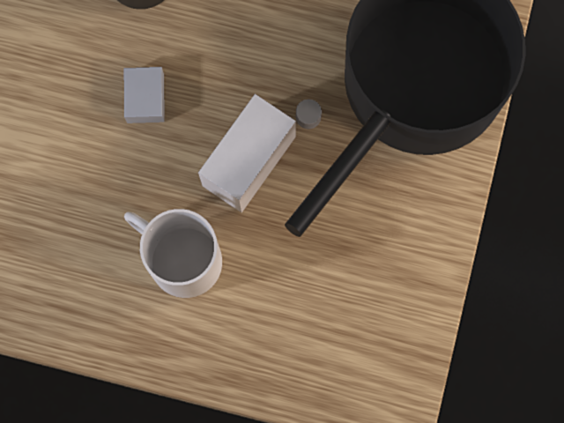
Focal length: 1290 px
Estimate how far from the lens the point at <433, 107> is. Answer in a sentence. In camera coordinates, the point at <433, 107> has a depth of 1.54 metres.
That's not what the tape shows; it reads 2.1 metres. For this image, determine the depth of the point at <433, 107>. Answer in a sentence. The point at <433, 107> has a depth from the camera of 2.1 metres.
